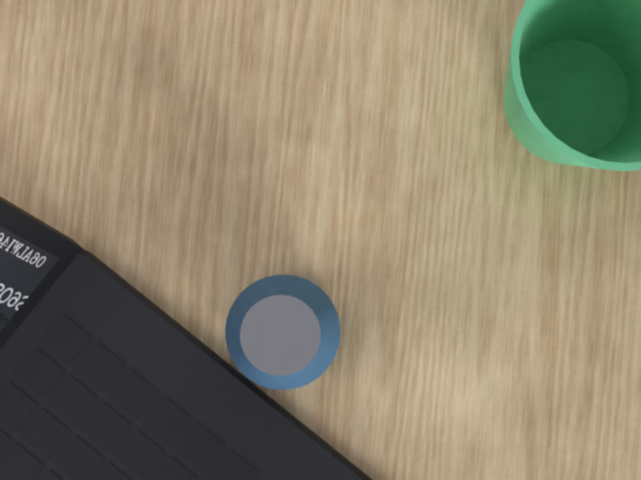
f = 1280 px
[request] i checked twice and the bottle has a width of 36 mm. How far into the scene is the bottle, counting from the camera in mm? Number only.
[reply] 381
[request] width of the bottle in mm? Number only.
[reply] 36
